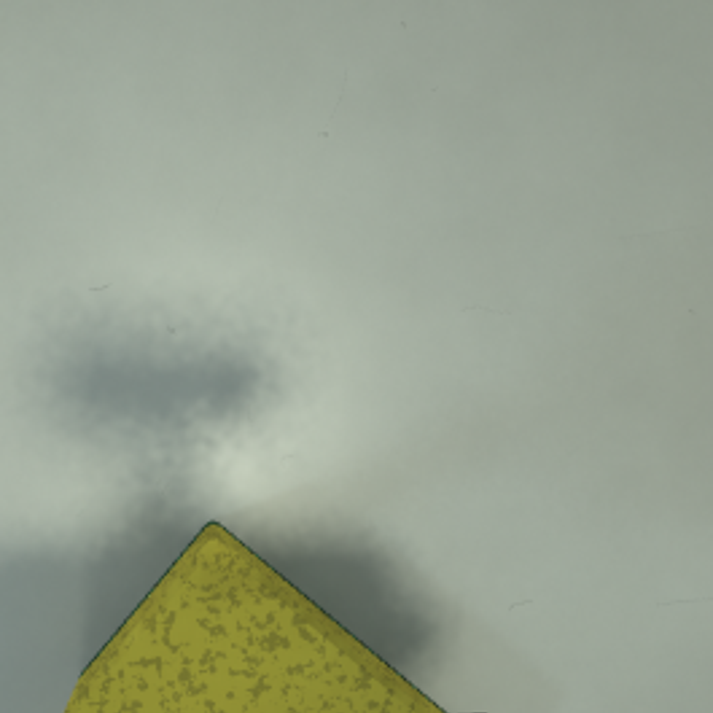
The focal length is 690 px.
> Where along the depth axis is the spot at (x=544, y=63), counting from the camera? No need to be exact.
roughly 23 cm
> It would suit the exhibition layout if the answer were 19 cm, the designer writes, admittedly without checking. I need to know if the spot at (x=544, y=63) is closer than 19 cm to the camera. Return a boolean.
false
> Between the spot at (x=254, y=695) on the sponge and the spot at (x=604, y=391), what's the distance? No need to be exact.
roughly 13 cm
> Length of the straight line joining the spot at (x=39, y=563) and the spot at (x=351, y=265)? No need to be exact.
roughly 13 cm
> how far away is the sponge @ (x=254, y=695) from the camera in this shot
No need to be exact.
roughly 17 cm
